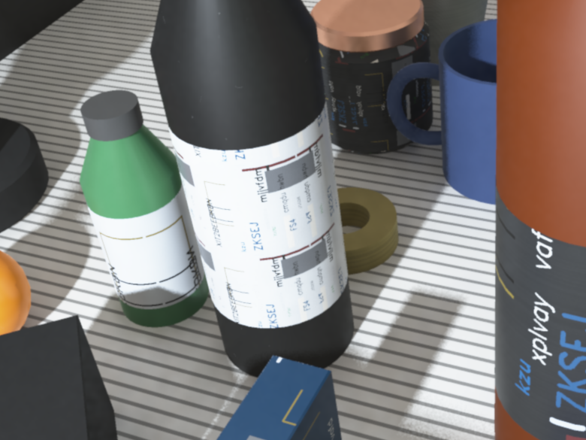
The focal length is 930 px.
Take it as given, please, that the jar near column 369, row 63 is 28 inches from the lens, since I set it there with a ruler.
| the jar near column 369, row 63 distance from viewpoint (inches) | 28 |
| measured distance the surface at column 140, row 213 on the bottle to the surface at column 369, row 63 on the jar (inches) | 9.1 |
